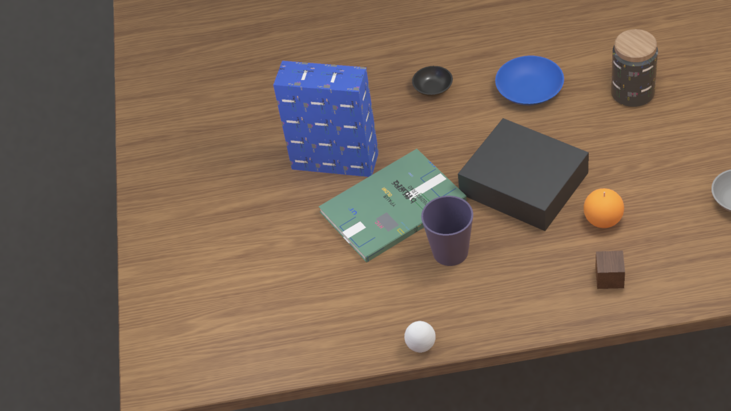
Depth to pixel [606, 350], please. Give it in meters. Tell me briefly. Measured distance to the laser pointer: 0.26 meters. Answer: Depth: 2.98 meters.
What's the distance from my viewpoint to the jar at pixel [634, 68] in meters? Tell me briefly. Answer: 2.45 meters or so.
